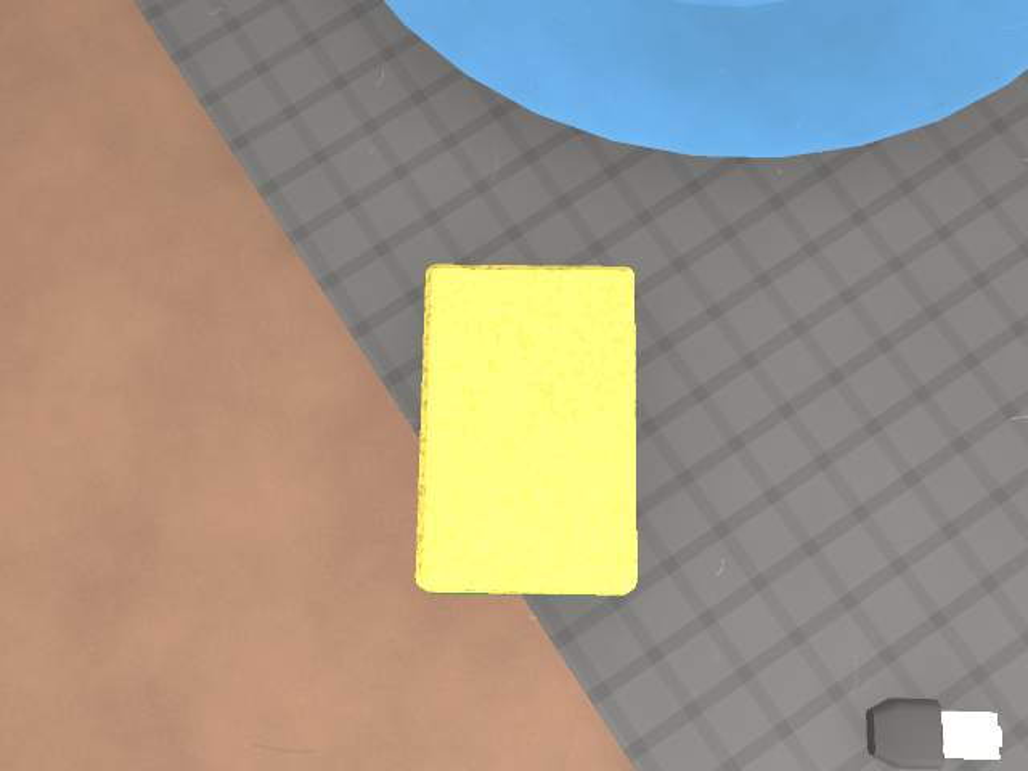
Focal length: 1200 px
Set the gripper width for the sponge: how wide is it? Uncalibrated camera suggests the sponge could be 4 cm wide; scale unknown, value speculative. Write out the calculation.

Distance from the camera ≈ 31.3 cm
Edges: (421, 430), (635, 430)
Size in pixels = 635 - 421 = 214 px
Physical size = distance from the camera * size in pixels / focal length = 31.3 * 214 / 1200 = 5.6 cm
